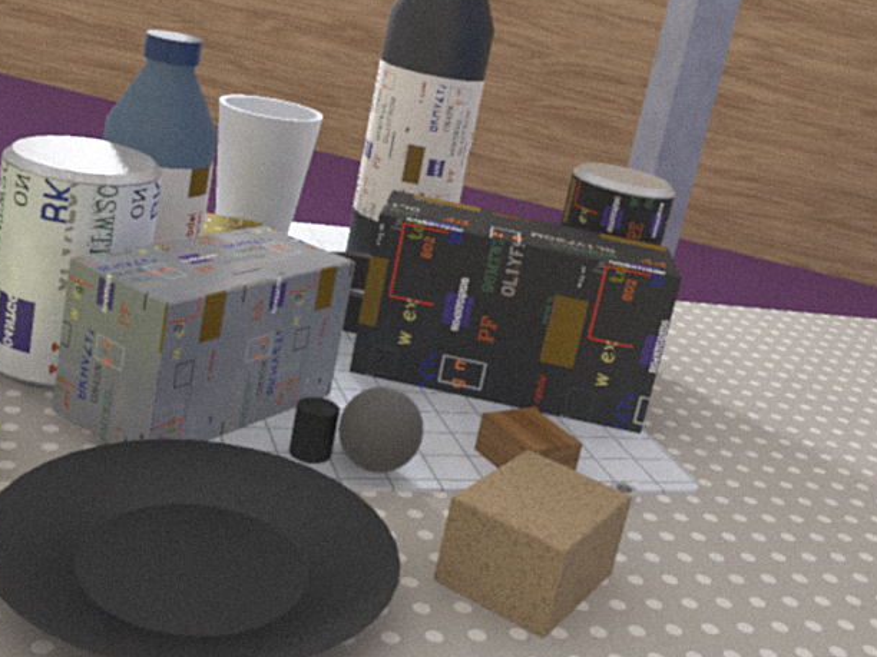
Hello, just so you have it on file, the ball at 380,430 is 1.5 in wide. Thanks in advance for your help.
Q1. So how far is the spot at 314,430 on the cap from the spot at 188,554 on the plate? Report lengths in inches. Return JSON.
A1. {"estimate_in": 4}

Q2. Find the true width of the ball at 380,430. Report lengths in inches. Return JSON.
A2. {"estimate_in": 1.5}

